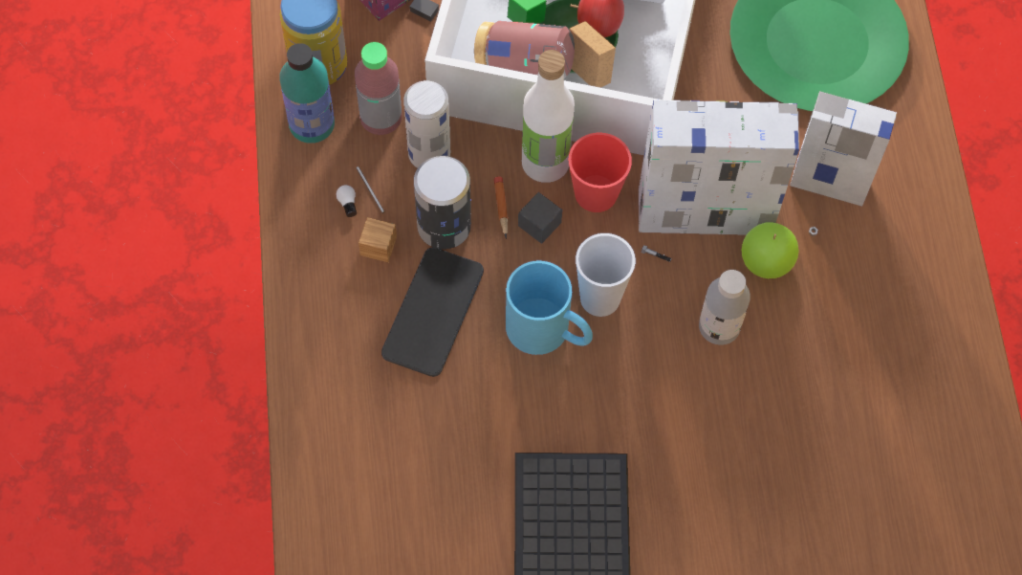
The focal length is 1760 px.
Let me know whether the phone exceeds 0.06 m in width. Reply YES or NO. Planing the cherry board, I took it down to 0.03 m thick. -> YES.
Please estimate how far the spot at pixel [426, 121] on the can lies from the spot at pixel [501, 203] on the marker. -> 0.15 m.
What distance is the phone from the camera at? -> 2.11 m.
